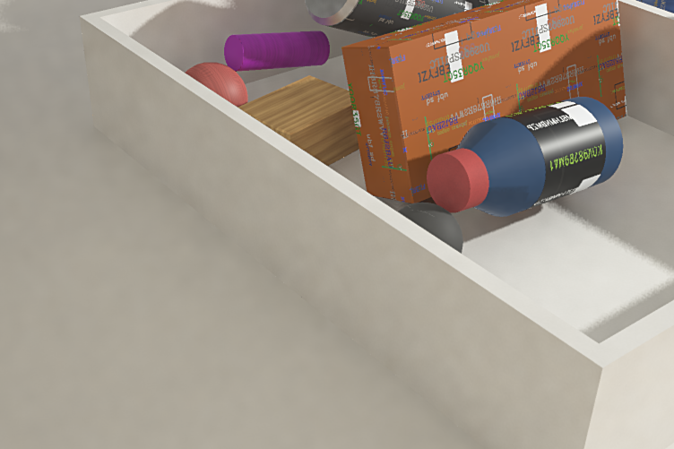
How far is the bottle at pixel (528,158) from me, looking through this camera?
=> 18.9 inches
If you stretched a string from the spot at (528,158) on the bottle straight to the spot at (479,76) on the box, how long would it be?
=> 3.2 inches
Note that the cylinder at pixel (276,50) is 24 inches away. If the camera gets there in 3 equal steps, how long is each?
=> 8 inches
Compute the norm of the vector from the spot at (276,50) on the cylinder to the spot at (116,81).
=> 4.1 inches
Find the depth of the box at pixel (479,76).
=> 21.1 inches
